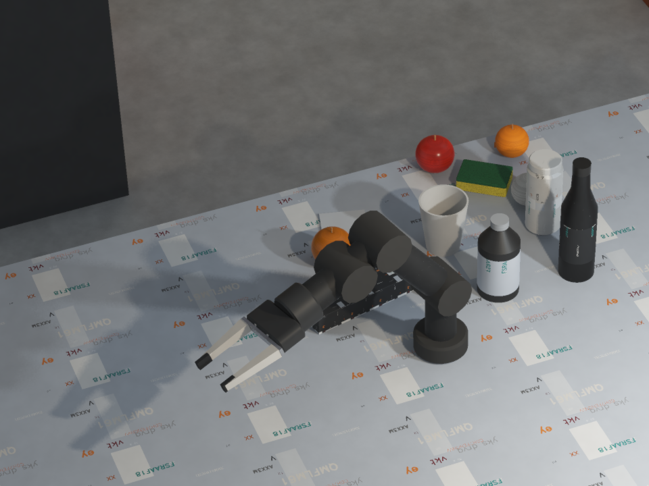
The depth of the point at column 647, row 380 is 3.77 meters.
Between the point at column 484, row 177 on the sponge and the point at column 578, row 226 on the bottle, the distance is 0.3 meters.
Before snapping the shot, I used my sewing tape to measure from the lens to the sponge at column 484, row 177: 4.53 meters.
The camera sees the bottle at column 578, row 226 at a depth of 4.25 meters.
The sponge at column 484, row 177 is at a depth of 4.53 meters.
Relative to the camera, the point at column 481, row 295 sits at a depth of 4.32 meters.
